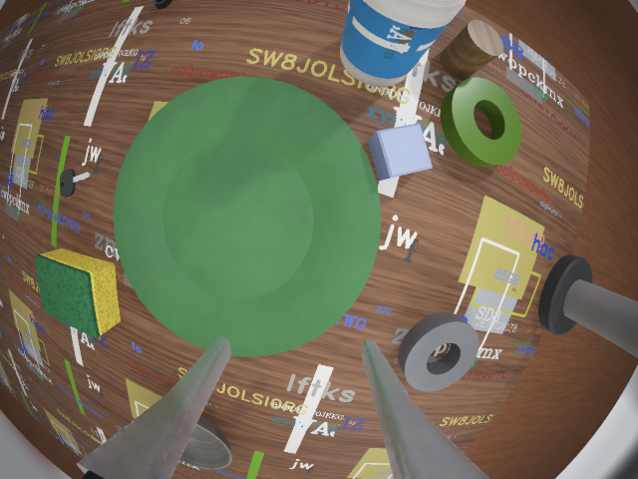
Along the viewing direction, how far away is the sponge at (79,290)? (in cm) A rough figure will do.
14
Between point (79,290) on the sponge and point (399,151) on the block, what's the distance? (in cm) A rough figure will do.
26
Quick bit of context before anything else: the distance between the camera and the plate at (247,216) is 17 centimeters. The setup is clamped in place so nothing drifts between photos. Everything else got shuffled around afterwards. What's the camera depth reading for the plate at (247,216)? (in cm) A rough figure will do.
17
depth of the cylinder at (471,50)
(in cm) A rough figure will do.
12
